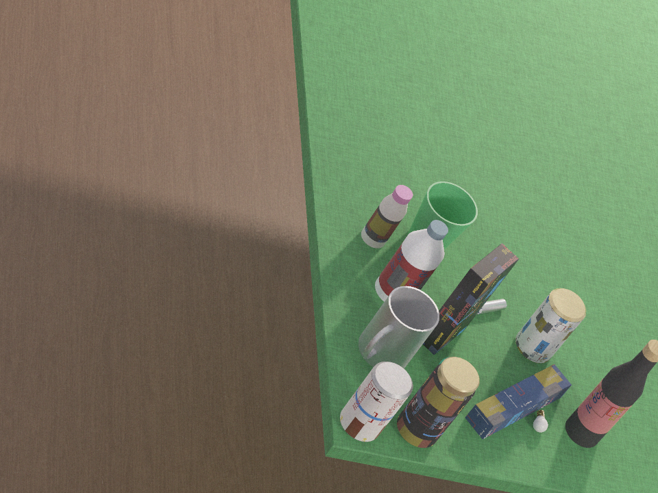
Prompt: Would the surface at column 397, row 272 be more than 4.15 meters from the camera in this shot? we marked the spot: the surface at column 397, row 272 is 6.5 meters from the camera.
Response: Yes

